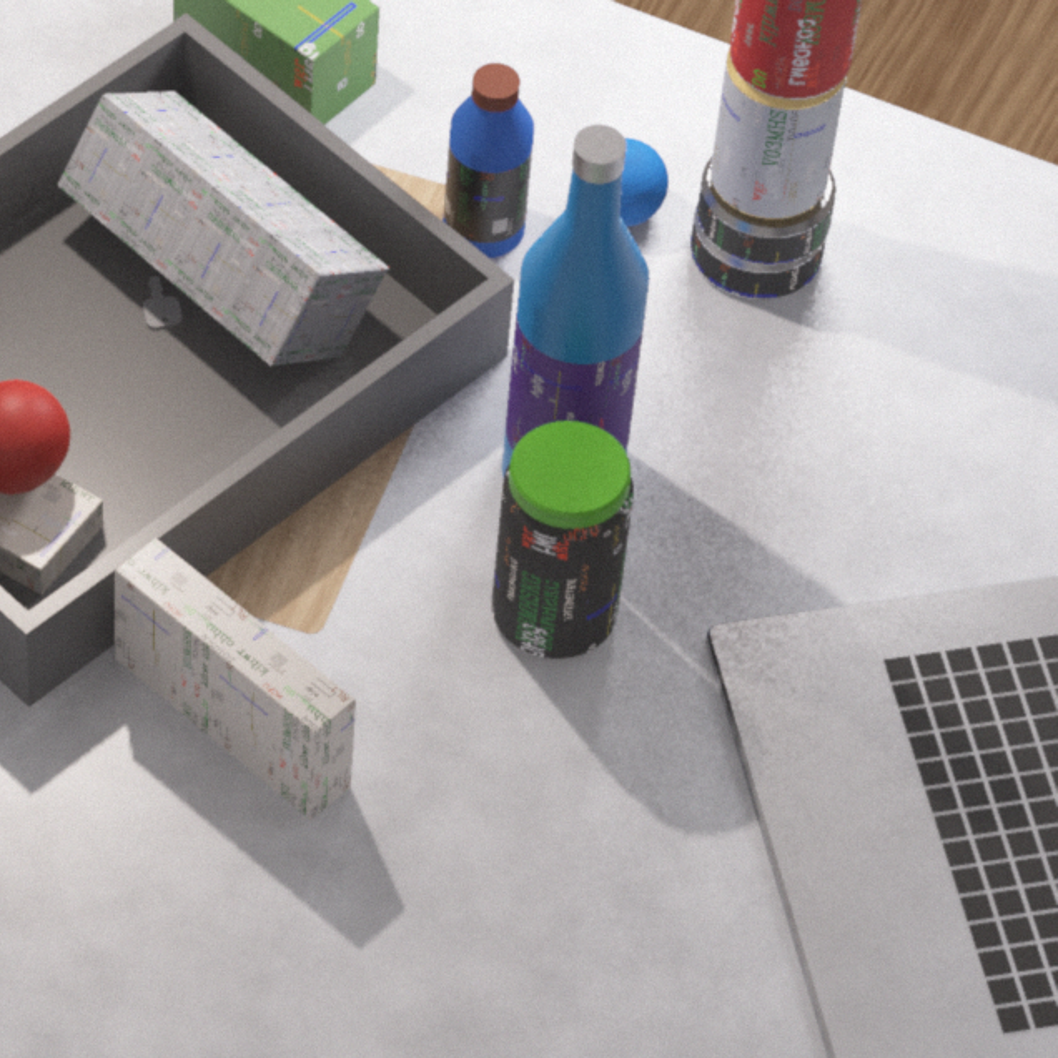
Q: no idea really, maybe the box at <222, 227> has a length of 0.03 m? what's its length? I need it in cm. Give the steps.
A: Distance from the camera ≈ 299.7 cm
Edge pixels: (90, 120), (351, 334)
Apparent span = √((351 - 90)² + (334 - 120)²) = 338 px
Focal length ≈ 4800 px
Physical span = distance from the camera · apparent span / focal length = 299.7 · 338 / 4800 = 21.1 cm
